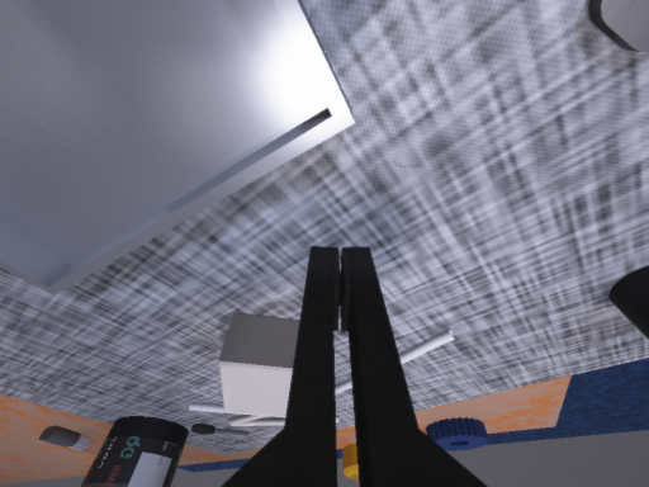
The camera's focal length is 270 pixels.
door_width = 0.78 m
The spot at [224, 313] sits 0.138 m from the camera.
